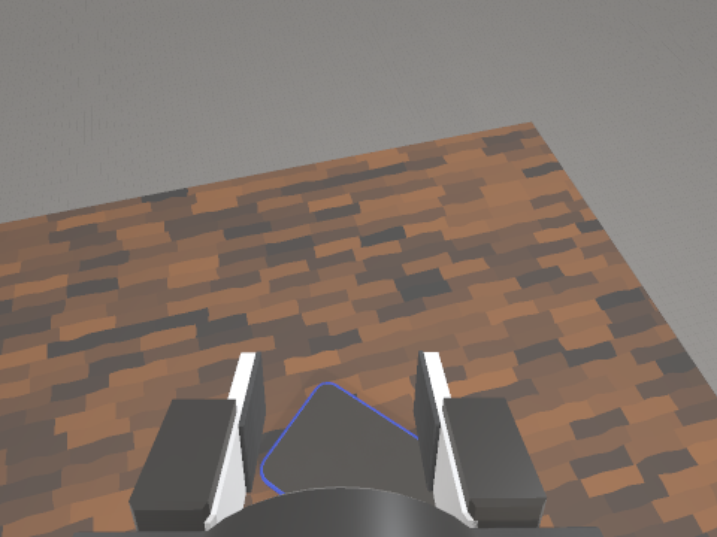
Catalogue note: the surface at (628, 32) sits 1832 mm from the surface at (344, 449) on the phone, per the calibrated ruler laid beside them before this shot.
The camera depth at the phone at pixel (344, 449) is 293 mm.
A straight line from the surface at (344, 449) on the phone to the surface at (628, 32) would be 1832 mm long.
